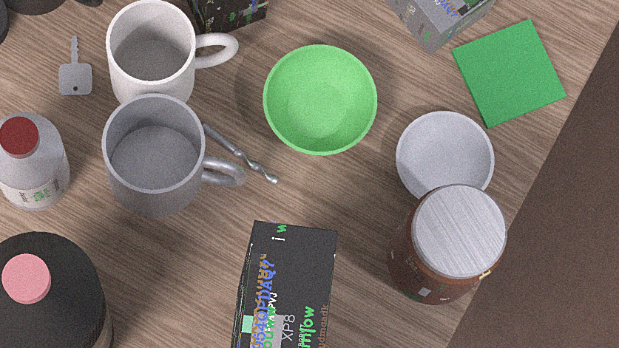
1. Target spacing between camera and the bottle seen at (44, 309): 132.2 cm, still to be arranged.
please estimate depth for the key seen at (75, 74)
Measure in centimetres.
137.2 cm
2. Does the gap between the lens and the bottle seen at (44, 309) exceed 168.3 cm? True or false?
false
